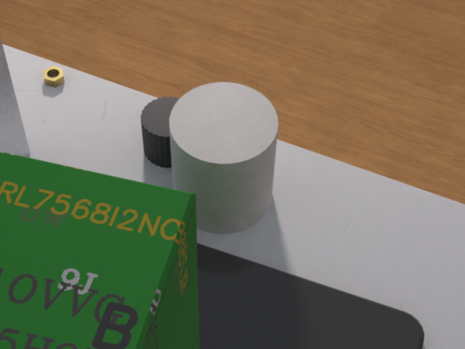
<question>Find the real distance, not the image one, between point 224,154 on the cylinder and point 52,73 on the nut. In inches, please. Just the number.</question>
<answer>5.3</answer>
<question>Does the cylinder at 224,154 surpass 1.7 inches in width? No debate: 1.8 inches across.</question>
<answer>Yes.</answer>
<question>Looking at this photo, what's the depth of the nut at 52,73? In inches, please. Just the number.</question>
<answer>18.5</answer>
